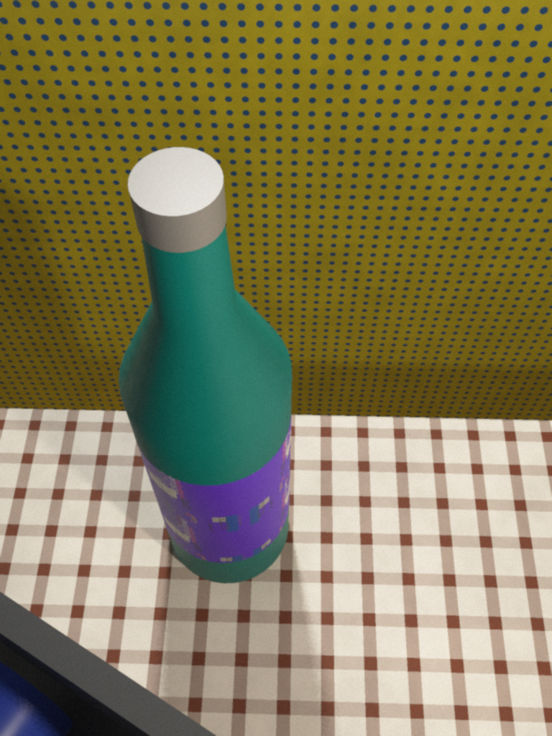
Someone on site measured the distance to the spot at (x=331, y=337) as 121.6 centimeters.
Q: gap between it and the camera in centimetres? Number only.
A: 121.6
